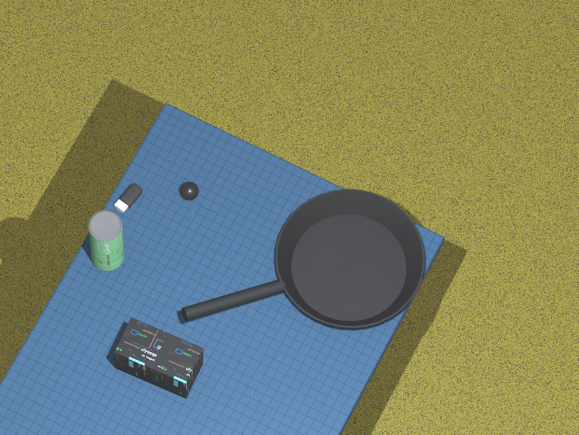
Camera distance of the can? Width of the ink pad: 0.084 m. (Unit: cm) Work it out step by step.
Real span ≈ 5.2 cm
Edges: (89, 241), (122, 239)
Span in pixels = √((122 − 89)² + (241 − 239)²) = 33 px
Focal length ≈ 2880 px
Distance from the camera = focal length × real span ÷ span in pixels = 2880 × 5.2 ÷ 33 = 453.8 cm
